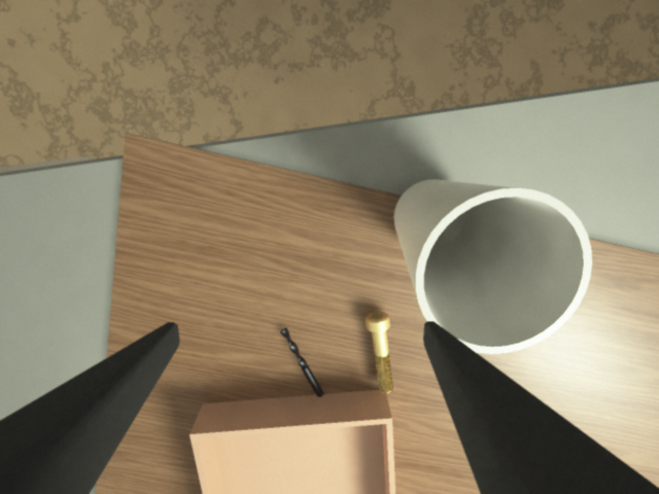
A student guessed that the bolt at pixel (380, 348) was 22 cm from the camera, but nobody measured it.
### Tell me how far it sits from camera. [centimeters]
approx. 26.3 cm

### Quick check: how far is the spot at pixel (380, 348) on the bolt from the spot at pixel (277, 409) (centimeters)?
approx. 8.3 cm

